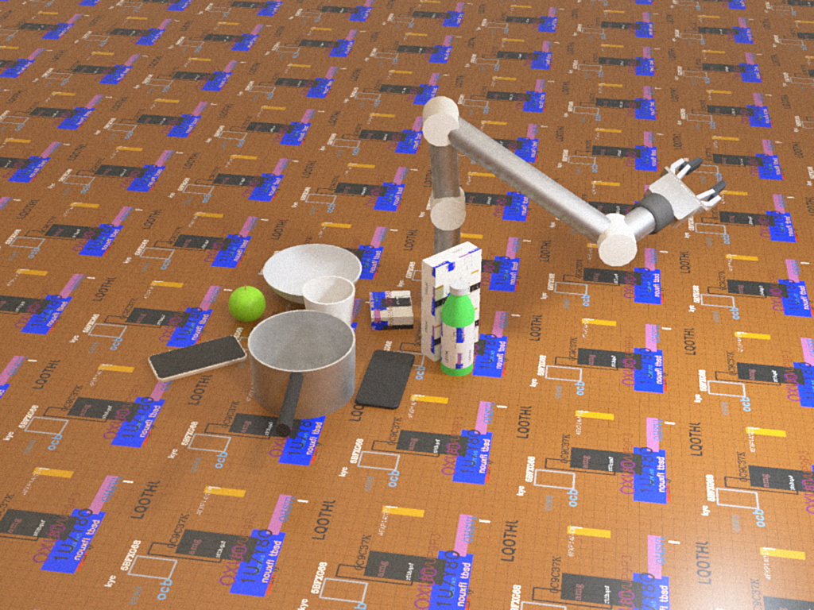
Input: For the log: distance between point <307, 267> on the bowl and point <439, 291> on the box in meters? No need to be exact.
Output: About 0.4 m.
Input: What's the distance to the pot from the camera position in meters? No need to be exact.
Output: About 2 m.
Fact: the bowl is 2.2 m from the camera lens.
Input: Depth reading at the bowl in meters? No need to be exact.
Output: 2.2 m.
